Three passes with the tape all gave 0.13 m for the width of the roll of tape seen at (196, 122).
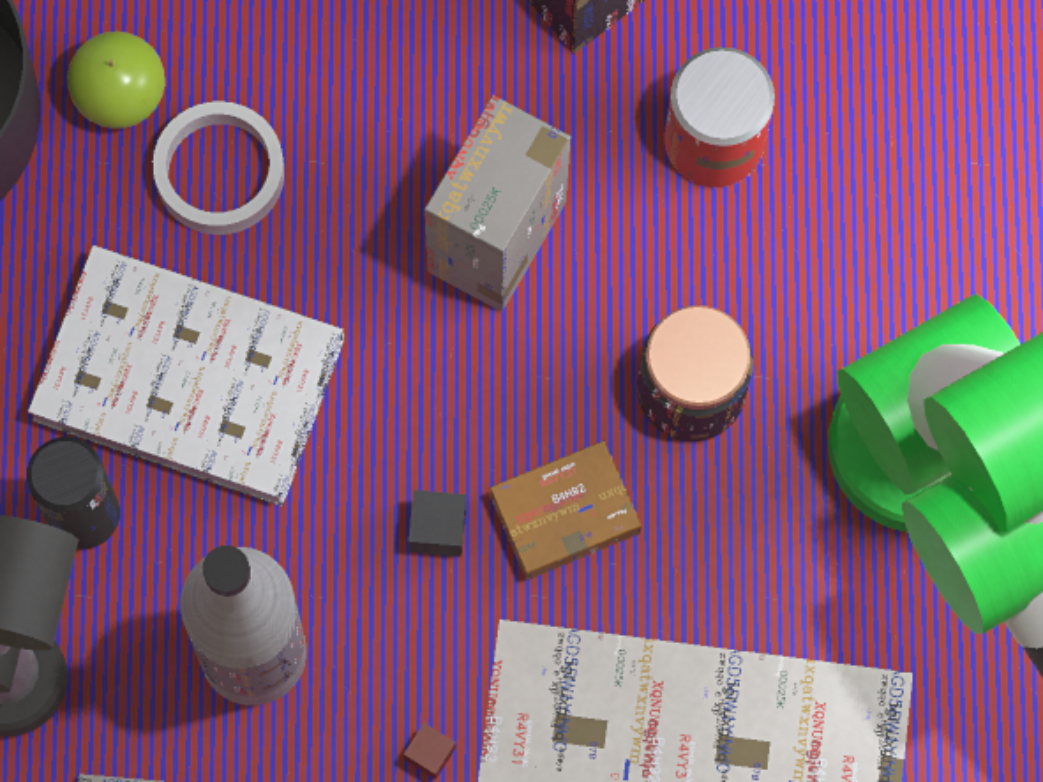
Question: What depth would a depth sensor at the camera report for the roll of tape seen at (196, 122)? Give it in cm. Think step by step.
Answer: Actual size = 13.0 cm (from the question)
Edge pixels: (154, 168), (283, 168)
Apparent size = 283 - 154 = 129 px
Focal length ≈ 3860 px
Depth = focal length · actual size / apparent size = 3860 · 13.0 / 129 = 389.0 cm
